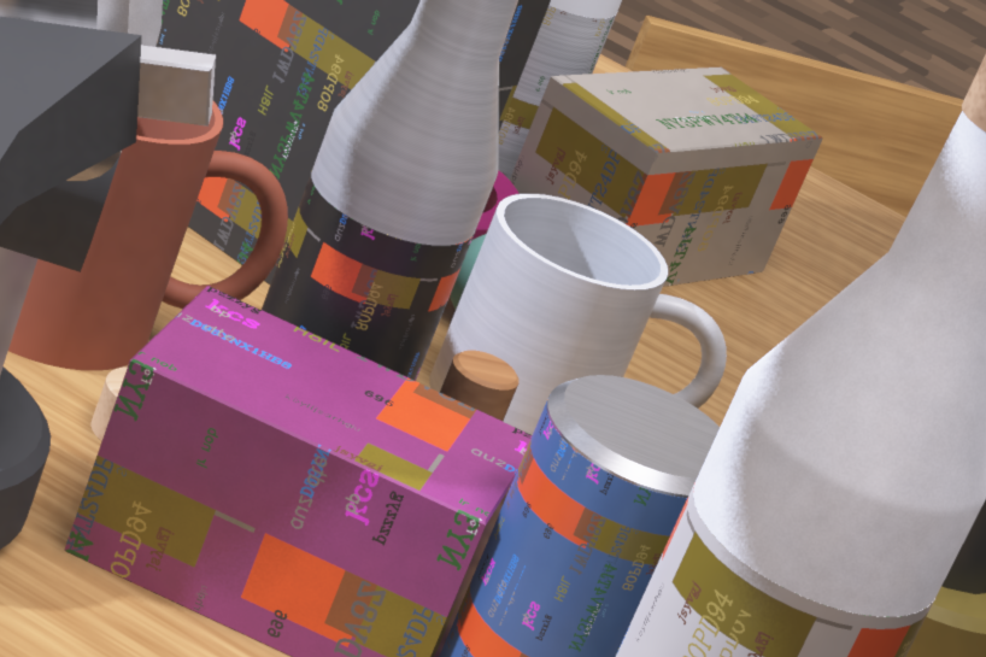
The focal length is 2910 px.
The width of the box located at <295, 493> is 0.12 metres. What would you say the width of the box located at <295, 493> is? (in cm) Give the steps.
True size ≈ 12.0 cm (as stated)
There's nothing to calculate: the width is 12.0 cm.
